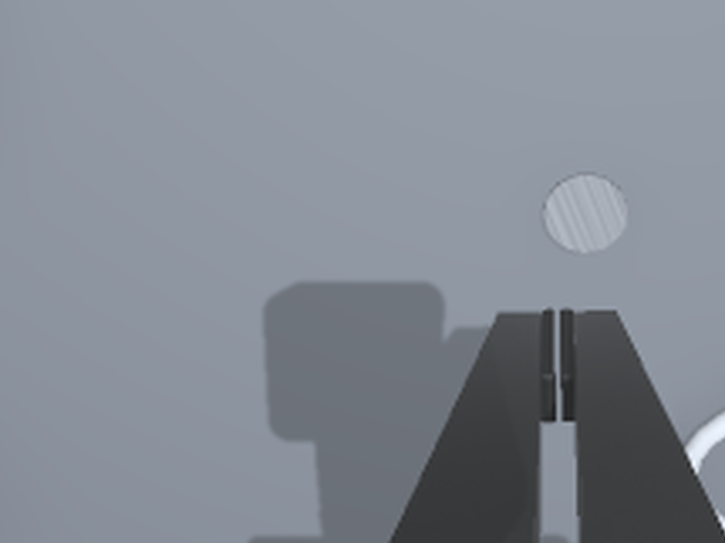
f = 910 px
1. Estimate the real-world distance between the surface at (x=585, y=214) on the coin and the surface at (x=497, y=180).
24mm
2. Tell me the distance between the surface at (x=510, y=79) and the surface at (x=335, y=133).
46mm
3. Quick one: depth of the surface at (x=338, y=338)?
260mm
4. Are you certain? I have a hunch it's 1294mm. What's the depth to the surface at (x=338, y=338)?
260mm
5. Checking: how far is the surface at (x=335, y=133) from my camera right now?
232mm
